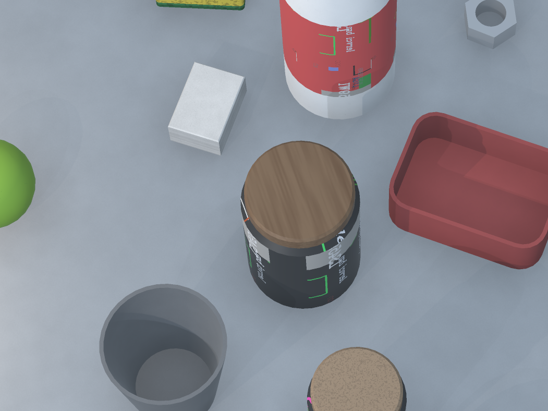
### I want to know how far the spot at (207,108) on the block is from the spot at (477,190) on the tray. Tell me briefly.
22 cm or so.

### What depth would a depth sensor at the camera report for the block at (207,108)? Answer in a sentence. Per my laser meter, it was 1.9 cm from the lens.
It looks closer to 165 cm, so I'd double-check that 1.9 cm.

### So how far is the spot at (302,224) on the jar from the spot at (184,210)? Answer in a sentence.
They're about 18 cm apart.

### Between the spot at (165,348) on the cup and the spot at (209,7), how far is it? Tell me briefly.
Somewhere around 30 cm.

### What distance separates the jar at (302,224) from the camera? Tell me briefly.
Somewhere near 150 cm.

